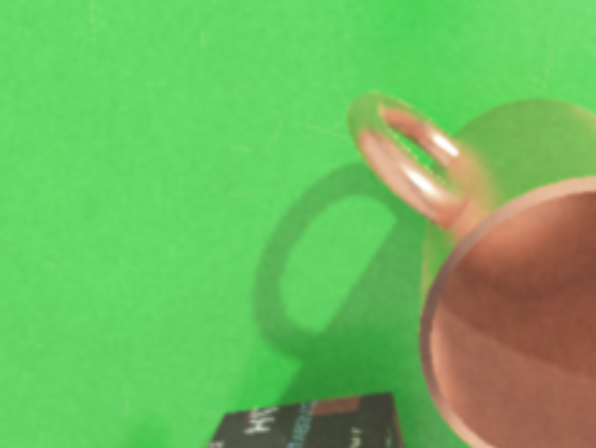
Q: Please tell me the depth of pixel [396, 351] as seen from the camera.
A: 0.273 m.
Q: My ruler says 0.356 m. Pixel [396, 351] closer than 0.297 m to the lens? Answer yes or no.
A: No.
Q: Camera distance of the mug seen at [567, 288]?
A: 0.318 m.
